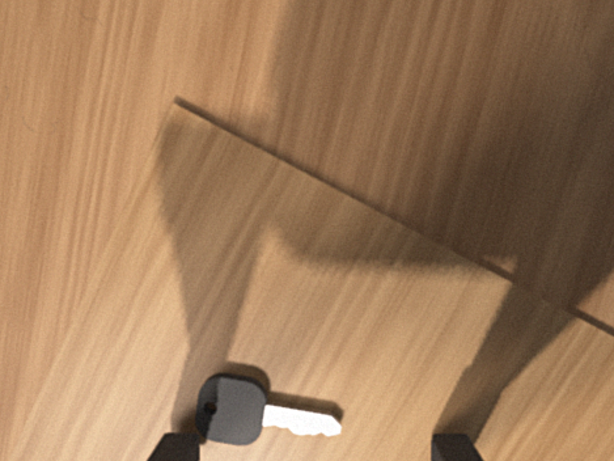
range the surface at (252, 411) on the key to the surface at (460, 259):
7cm
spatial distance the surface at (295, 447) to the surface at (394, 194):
7cm
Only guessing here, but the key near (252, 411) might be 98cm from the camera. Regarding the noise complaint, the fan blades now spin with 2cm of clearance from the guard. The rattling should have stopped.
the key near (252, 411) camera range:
11cm
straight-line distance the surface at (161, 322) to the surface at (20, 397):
5cm
